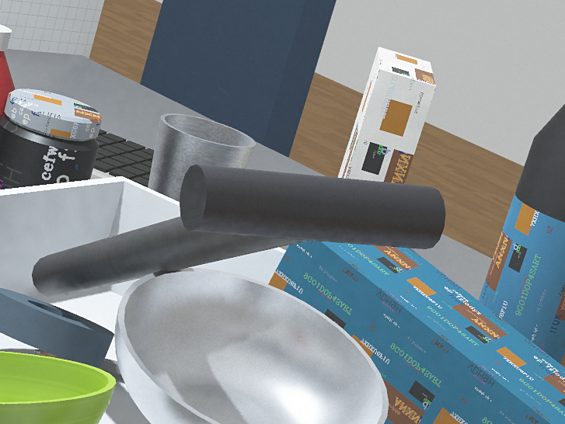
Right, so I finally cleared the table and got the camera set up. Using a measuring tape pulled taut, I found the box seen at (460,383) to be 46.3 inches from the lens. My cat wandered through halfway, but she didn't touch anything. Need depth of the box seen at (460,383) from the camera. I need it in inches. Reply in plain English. 46.3 inches, as you mentioned.
